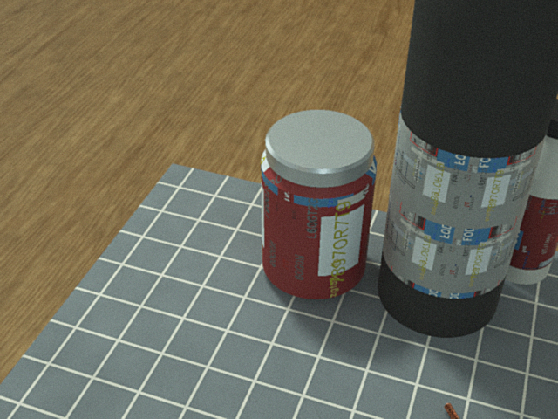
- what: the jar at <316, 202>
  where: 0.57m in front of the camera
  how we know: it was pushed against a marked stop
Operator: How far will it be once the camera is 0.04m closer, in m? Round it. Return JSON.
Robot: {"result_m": 0.53}
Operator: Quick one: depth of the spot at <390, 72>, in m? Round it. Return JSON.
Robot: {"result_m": 2.48}
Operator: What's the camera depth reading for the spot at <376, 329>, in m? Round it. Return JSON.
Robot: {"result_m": 0.62}
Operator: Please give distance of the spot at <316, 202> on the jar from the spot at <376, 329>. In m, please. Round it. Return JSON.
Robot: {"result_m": 0.13}
